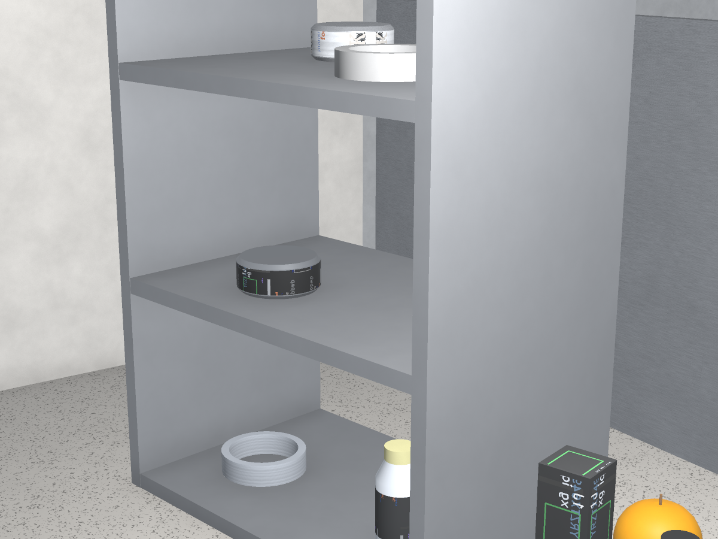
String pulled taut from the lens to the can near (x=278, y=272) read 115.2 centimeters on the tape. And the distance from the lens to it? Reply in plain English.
115.2 centimeters, going by the figure you gave.
